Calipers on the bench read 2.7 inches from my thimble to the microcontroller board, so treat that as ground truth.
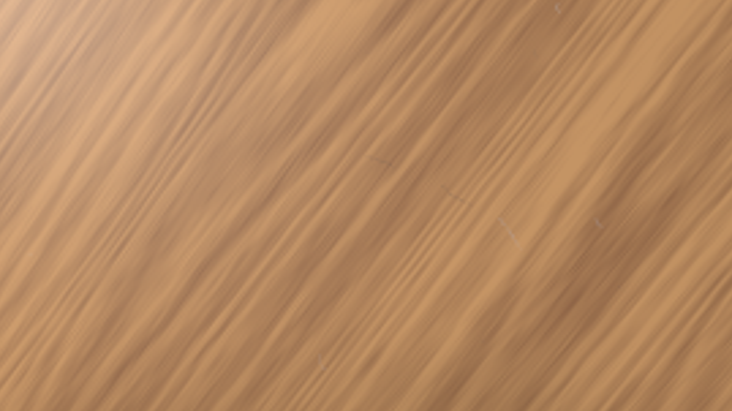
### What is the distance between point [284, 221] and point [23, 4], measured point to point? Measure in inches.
Close to 3.4 inches.

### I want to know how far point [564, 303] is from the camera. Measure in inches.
8.8 inches, roughly.

